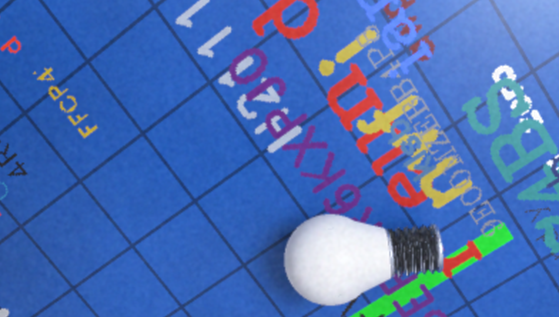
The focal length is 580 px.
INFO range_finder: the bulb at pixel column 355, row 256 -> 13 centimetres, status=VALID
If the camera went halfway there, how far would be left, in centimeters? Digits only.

6.5

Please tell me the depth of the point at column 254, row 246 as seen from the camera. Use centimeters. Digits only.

15.2

